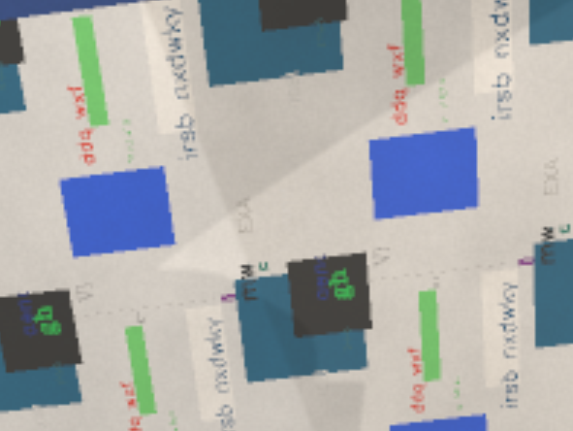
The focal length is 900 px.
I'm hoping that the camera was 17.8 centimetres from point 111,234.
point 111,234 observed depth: 17.1 centimetres.
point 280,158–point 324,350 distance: 3.9 centimetres.
